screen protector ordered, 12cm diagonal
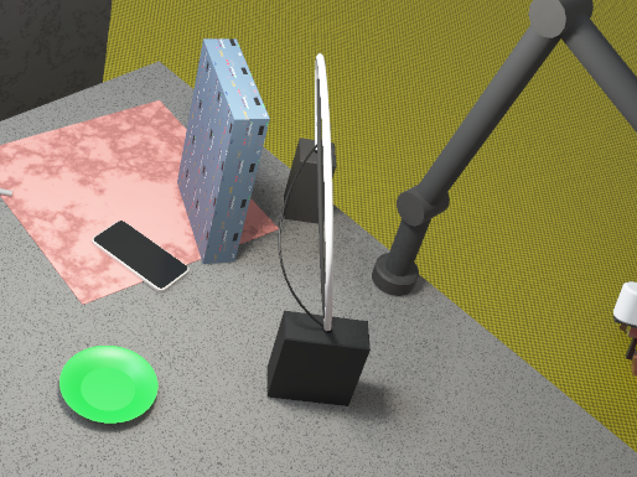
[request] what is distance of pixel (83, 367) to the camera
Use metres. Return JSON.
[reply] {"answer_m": 1.69}
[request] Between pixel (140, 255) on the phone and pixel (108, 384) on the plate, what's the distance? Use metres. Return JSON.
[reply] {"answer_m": 0.27}
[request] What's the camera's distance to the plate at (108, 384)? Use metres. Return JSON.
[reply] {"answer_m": 1.68}
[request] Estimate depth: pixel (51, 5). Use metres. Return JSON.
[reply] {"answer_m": 2.21}
